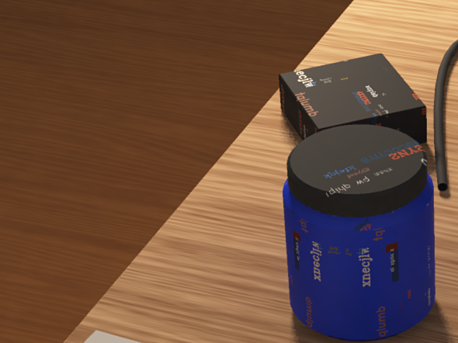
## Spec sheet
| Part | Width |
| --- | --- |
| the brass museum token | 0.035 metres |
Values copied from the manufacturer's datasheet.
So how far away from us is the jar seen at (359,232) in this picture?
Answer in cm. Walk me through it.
Actual size ≈ 8.2 cm
Opposite edges: (286, 234), (434, 231)
Size in the image = √((434 − 286)² + (234 − 231)²) = 148 px
Focal length ≈ 1810 px
Distance = focal length × actual size ÷ size in the image = 1810 × 8.2 ÷ 148 = 100.3 cm
